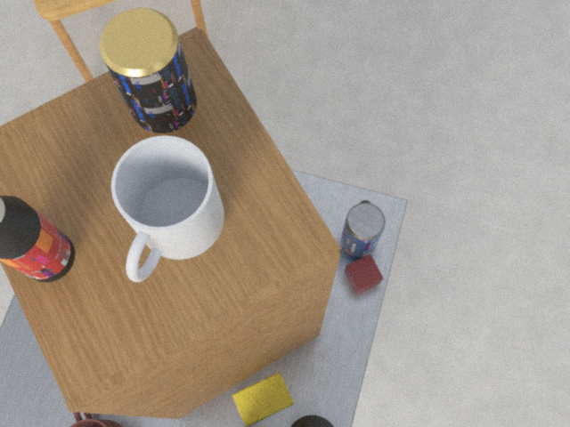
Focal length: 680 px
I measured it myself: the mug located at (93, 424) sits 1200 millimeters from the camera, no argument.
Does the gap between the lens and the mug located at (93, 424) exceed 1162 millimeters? yes
